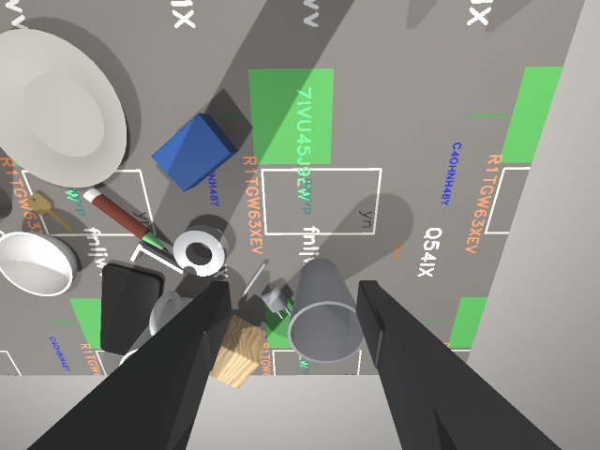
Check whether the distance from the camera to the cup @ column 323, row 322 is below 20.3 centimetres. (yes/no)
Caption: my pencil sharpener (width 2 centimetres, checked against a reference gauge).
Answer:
no
